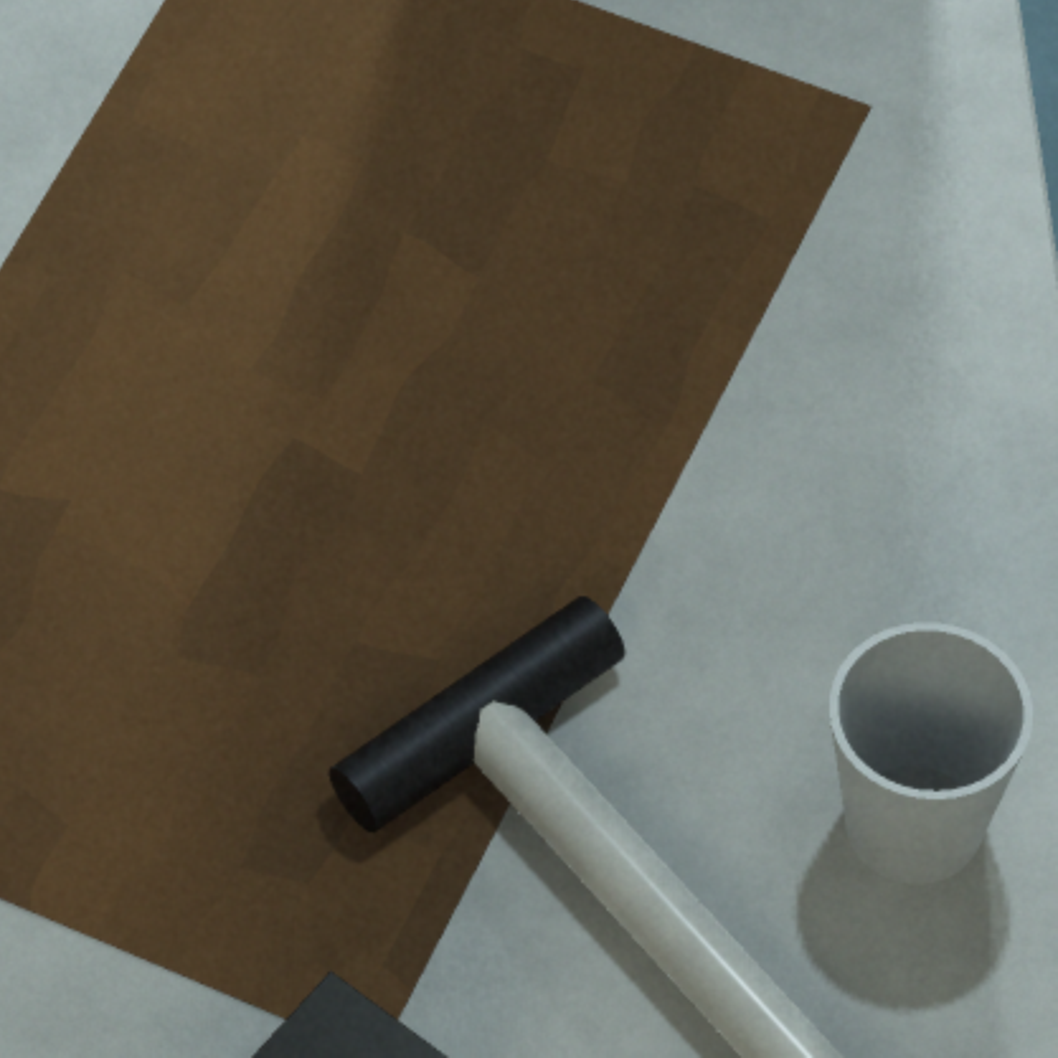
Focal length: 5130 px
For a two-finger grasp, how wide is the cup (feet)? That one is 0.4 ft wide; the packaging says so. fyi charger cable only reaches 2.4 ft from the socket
0.4 ft

